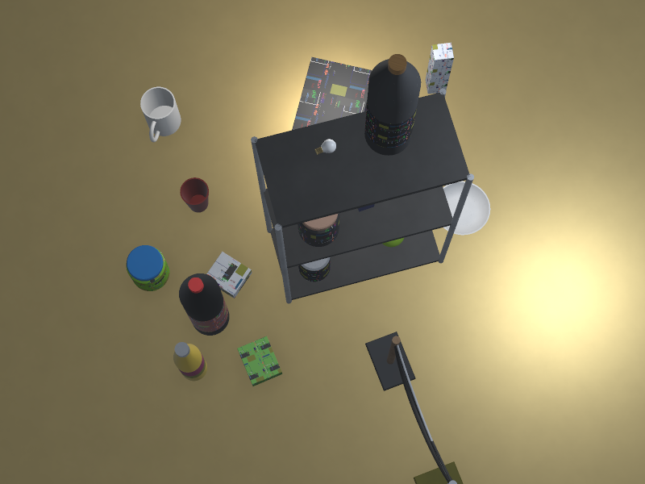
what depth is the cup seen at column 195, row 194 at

Close to 2.73 m.

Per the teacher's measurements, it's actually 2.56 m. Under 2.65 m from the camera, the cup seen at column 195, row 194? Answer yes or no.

Yes.

